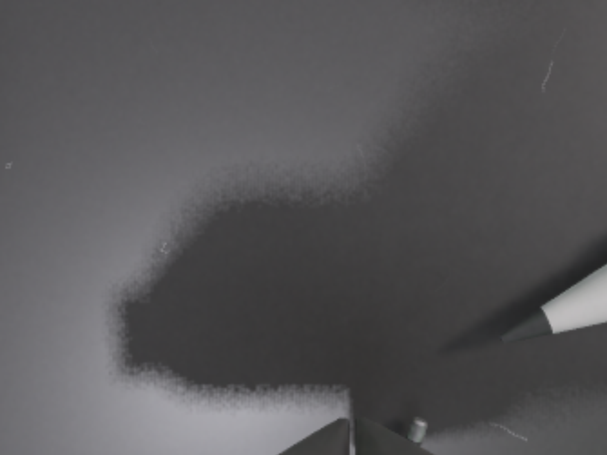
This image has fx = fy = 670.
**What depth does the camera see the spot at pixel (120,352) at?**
147 mm

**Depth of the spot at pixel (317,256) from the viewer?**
141 mm

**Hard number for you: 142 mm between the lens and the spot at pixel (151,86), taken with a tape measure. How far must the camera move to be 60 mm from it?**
82 mm

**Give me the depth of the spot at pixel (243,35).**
140 mm

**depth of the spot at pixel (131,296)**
145 mm

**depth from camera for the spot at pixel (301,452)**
93 mm

